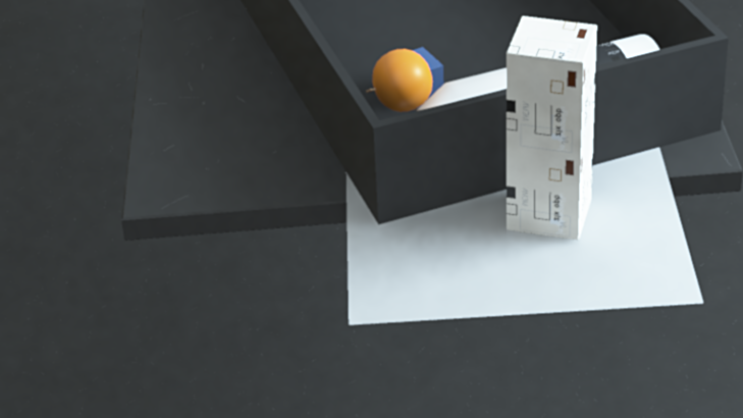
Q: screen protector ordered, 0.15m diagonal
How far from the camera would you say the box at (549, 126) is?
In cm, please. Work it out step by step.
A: Physical span ≈ 8.4 cm
Edge pixels: (506, 126), (592, 129)
Span in the image = √((592 - 506)² + (129 - 126)²) = 86 px
Focal length ≈ 1700 px
Depth = focal length · physical span / span in the image = 1700 · 8.4 / 86 = 166.0 cm
